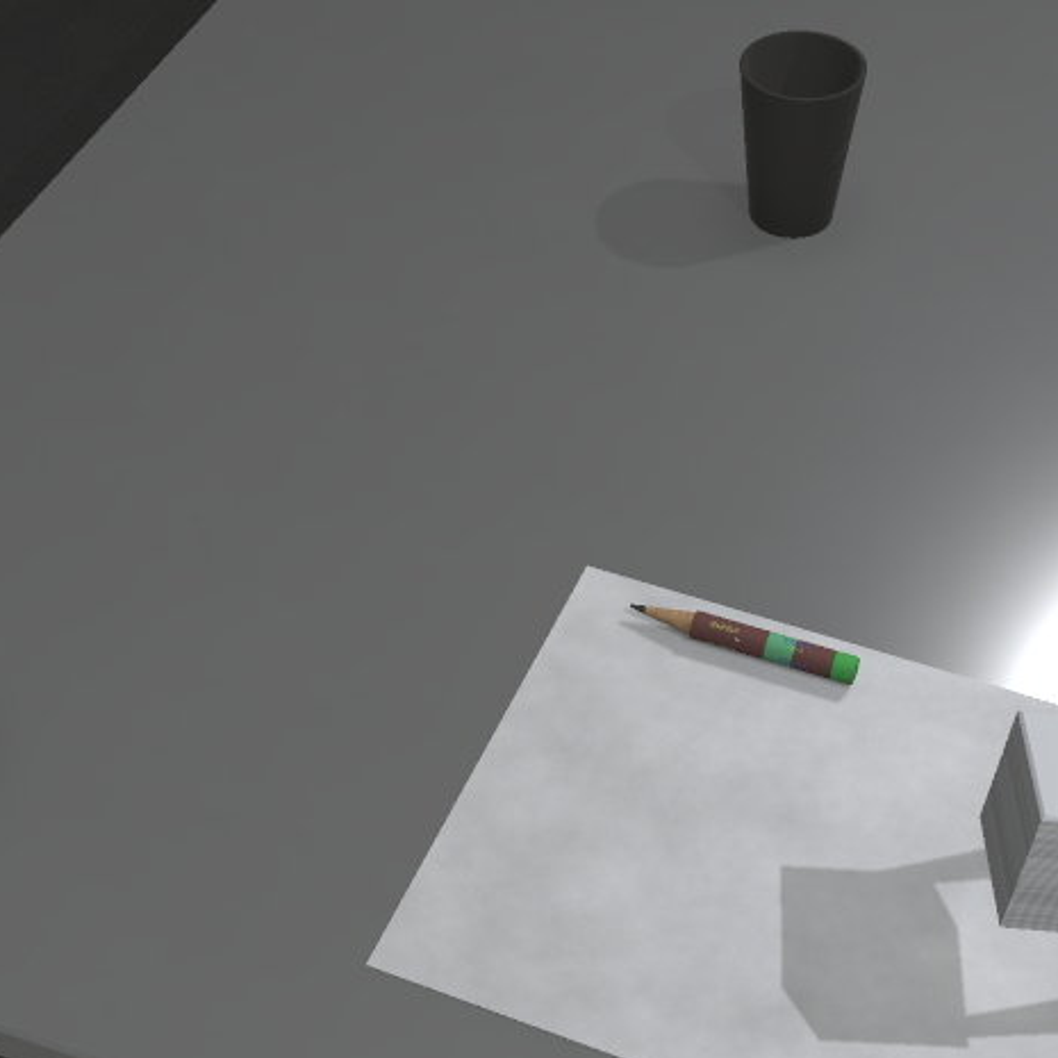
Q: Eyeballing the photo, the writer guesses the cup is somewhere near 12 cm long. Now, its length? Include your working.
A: Depth: about 116.1 cm
Opposite edges: (803, 32), (803, 237)
Span in pixels = 237 - 32 = 205 px
Focal length: about 1870 px
Physical span = depth * span in pixels / focal length = 116.1 * 205 / 1870 = 12.7 cm
